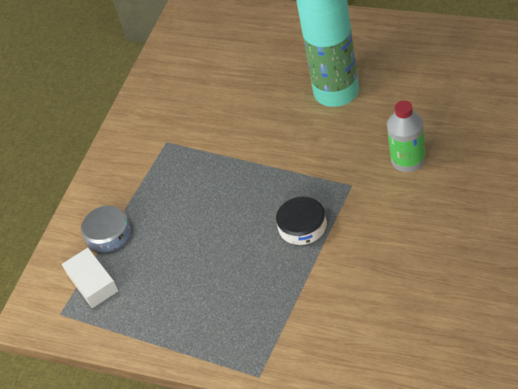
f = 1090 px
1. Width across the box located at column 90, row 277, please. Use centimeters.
I'd estimate 6 centimeters.
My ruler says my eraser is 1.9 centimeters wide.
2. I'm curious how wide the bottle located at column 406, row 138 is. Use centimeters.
Probably around 6 centimeters.
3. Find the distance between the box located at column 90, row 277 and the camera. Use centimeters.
About 186 centimeters from the camera.
